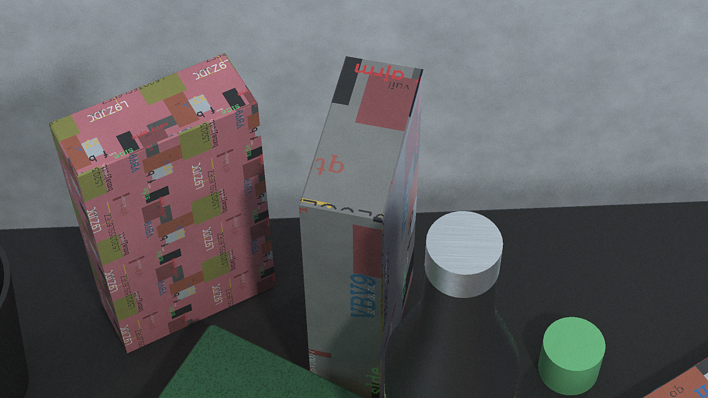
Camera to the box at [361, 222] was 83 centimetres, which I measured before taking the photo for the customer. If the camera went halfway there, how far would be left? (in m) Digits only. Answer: 0.415
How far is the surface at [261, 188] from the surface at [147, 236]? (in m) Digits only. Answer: 0.088
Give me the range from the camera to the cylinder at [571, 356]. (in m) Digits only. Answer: 1.008
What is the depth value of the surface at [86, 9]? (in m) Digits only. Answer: 1.539
